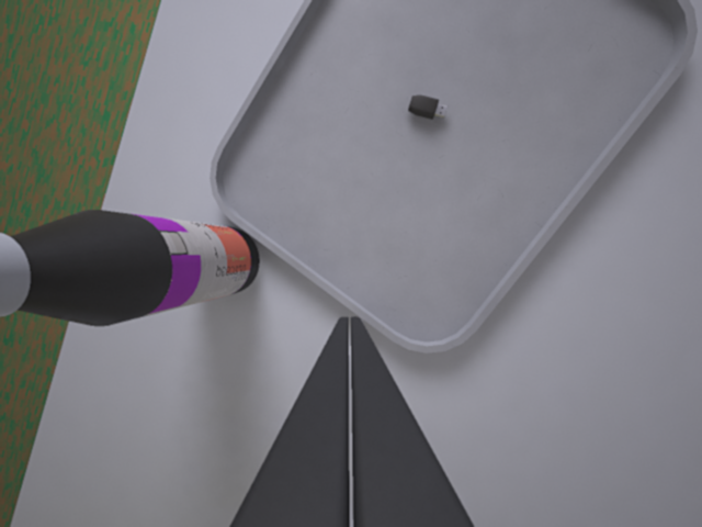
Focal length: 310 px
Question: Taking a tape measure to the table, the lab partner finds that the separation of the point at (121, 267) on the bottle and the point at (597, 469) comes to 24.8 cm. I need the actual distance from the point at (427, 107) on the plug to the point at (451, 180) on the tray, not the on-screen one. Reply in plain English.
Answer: Between the point at (427, 107) on the plug and the point at (451, 180) on the tray, the distance is 4.1 cm.

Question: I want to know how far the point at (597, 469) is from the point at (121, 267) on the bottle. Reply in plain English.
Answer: The 3D distance between the point at (121, 267) on the bottle and the point at (597, 469) comes to 24.8 cm.

